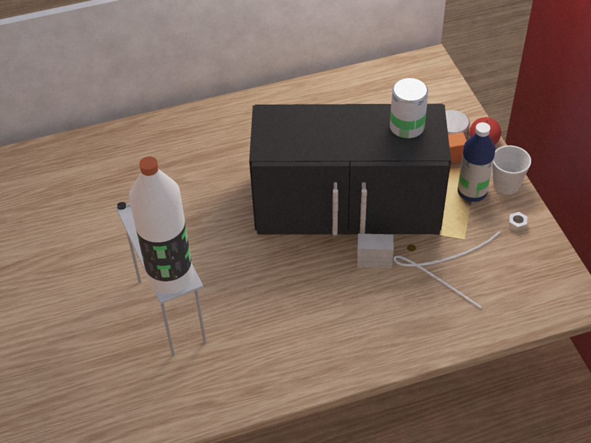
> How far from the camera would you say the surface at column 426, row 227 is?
221cm
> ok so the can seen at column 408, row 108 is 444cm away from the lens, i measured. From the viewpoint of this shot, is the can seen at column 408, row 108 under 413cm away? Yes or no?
No
